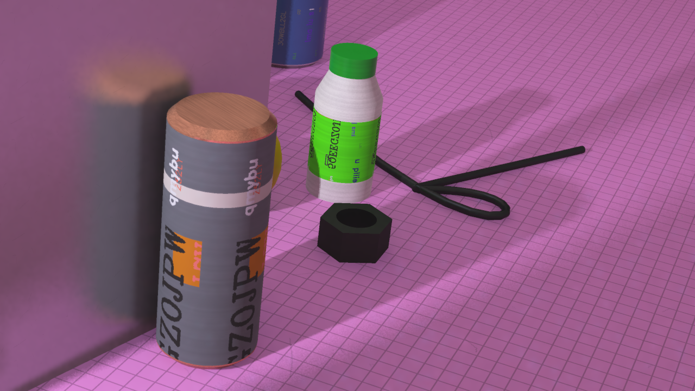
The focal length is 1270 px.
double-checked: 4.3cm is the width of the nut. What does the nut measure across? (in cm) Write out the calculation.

True size = 4.3 cm (from the question)
No estimate is needed, so the answer is 4.3 cm.
